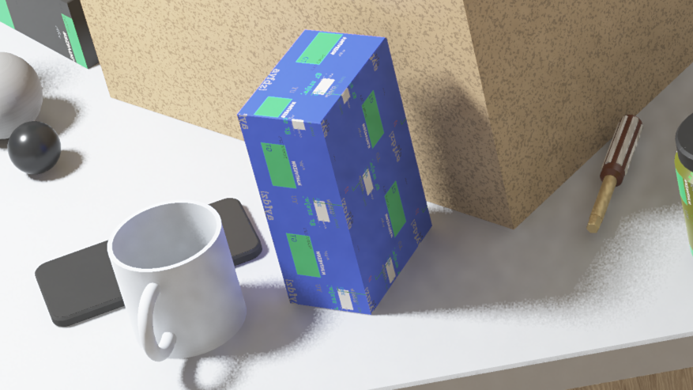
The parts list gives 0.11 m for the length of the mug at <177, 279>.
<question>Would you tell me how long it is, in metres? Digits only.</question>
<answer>0.11</answer>
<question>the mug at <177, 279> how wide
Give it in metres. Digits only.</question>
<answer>0.08</answer>
